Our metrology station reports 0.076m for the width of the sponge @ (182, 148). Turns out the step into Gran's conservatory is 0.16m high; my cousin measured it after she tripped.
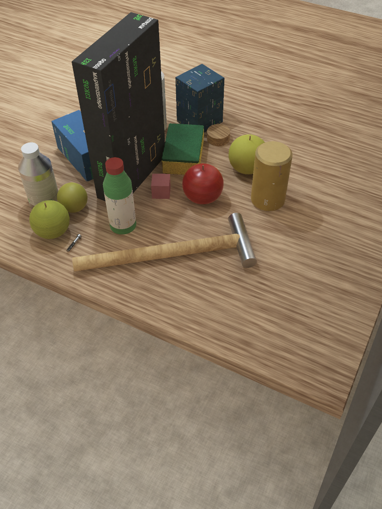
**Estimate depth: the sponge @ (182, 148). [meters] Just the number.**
1.166

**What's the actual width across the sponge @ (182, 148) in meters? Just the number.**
0.076

